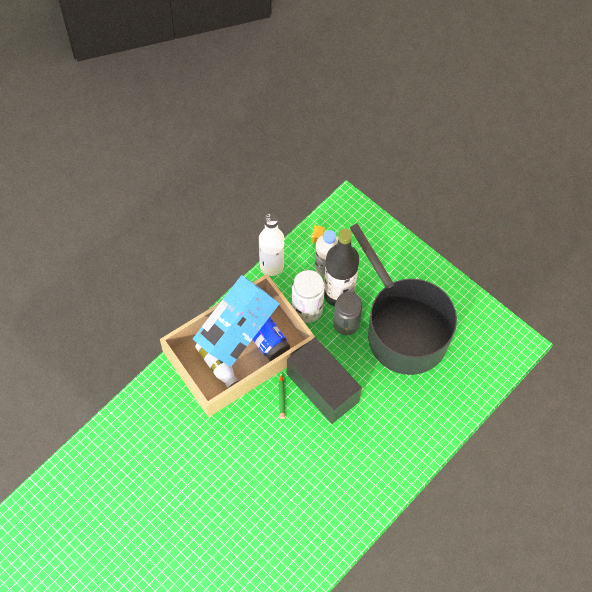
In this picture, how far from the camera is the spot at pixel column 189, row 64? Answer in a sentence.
I'd say 417 centimetres.
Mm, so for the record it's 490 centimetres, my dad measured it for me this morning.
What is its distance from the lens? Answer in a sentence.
You said it's 490 centimetres.
